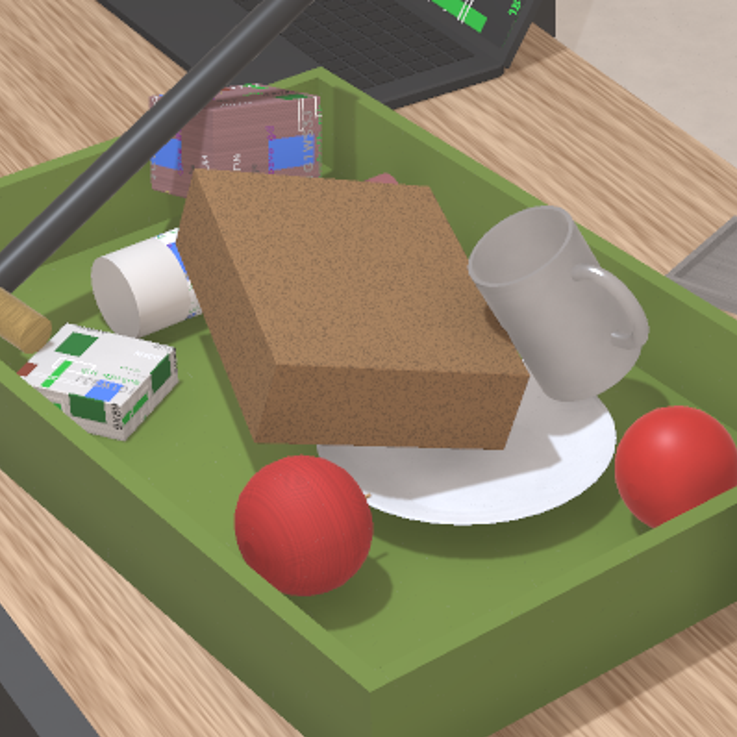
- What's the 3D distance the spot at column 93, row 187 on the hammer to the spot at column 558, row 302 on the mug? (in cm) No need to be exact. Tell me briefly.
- approx 35 cm
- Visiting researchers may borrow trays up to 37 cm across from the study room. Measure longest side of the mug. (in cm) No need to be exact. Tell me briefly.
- Looks like 13 cm.
